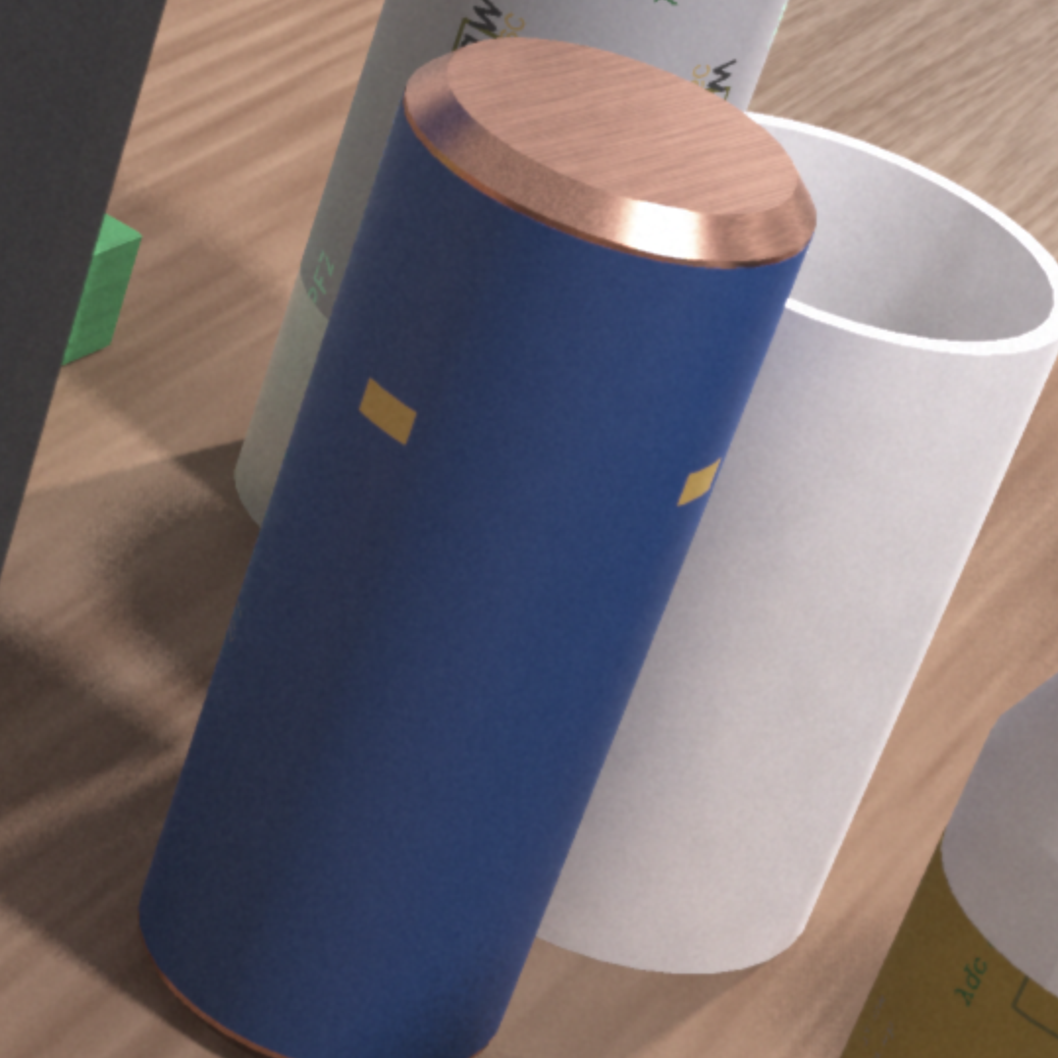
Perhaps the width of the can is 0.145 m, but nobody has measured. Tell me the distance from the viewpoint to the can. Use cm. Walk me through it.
Actual size ≈ 5.2 cm
Endpoints: (273, 490), (653, 640)
Size in the image = √((653 − 273)² + (640 − 490)²) = 409 px
Focal length ≈ 3870 px
Distance = focal length × actual size / size in the image = 3870 × 5.2 / 409 = 49.2 cm
